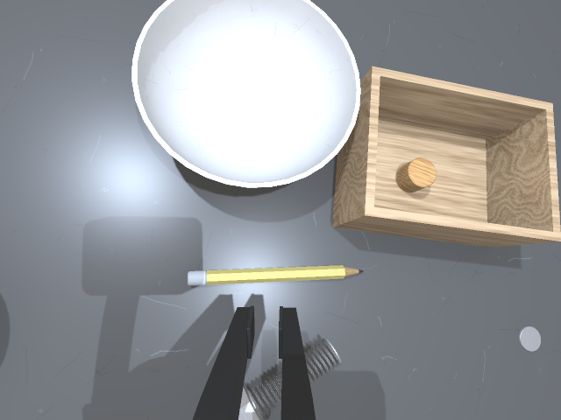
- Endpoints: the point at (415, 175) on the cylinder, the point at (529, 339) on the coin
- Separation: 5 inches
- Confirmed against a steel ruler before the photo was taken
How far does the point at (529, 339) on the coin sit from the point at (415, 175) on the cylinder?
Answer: 5 inches
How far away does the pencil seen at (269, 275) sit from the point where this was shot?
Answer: 7.3 inches
